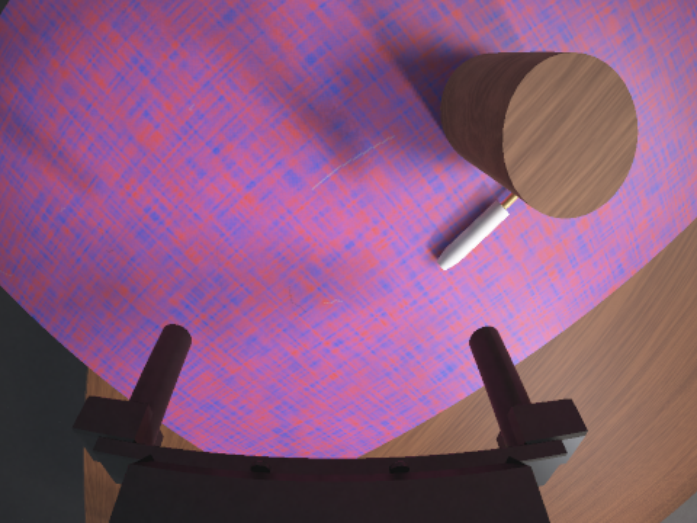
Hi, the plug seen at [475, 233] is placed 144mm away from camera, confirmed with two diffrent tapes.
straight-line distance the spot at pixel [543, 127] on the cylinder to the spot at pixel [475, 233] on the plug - 64mm.
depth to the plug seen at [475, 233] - 144mm.
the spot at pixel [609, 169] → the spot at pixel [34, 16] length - 195mm.
